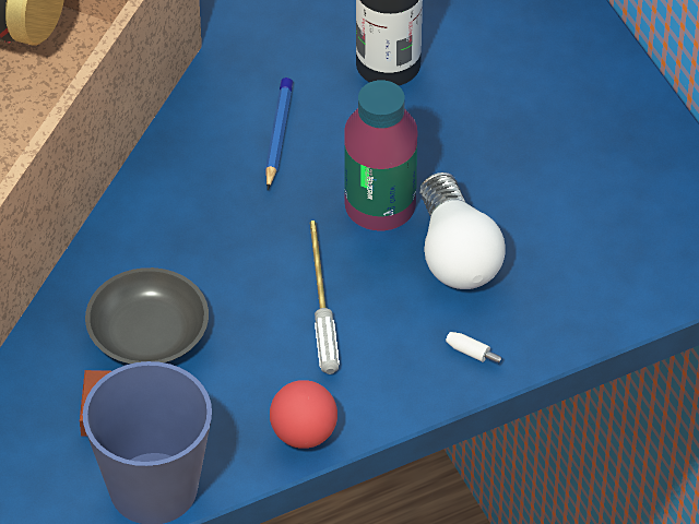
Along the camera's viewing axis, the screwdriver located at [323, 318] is 2.11m out.
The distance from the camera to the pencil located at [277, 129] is 2.22m.
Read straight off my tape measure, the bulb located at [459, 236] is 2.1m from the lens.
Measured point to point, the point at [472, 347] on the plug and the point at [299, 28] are 0.31m apart.
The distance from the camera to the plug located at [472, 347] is 2.09m.
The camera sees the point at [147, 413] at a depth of 2.03m.
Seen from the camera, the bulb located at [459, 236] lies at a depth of 2.1m.
